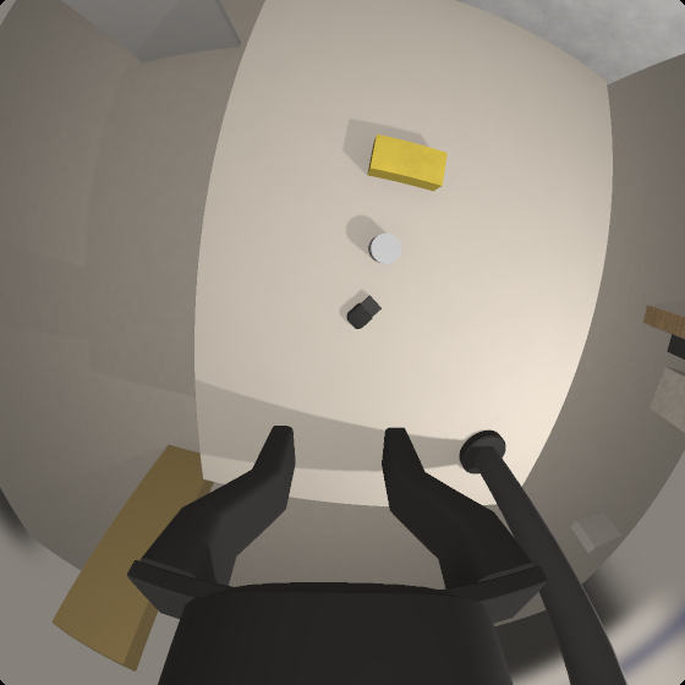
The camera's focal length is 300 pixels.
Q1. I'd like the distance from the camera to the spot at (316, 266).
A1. approx. 391 millimeters

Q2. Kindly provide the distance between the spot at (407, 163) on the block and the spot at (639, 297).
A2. approx. 2009 millimeters

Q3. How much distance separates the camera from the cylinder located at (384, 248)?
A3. approx. 353 millimeters

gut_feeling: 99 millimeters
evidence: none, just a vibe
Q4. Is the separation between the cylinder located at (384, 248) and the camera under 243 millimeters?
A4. nope

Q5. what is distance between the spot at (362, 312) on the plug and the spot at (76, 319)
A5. approx. 1717 millimeters

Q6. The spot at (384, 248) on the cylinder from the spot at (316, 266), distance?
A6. approx. 96 millimeters

